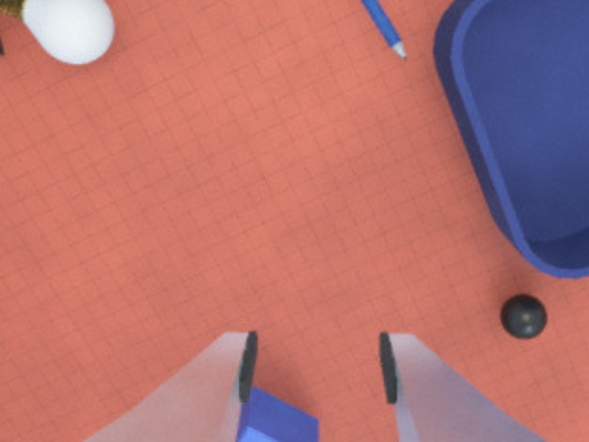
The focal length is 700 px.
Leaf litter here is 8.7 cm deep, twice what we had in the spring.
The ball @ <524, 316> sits 38.3 cm from the camera.
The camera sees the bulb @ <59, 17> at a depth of 33.2 cm.
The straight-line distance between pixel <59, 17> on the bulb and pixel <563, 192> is 27.6 cm.
